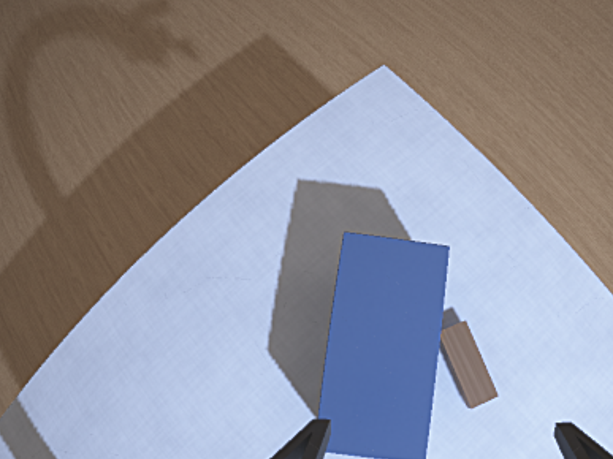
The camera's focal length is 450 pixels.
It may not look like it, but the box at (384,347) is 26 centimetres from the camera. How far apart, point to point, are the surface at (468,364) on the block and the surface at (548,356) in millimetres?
77 millimetres

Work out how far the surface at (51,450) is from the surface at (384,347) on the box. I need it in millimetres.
344 millimetres

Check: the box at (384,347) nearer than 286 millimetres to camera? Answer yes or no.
yes

